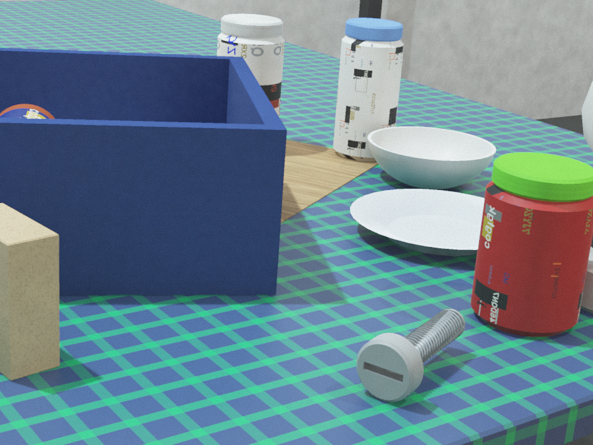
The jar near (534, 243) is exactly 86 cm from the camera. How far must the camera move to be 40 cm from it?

46 cm

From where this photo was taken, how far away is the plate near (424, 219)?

115.4 cm

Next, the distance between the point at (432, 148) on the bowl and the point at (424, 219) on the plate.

23.5 cm

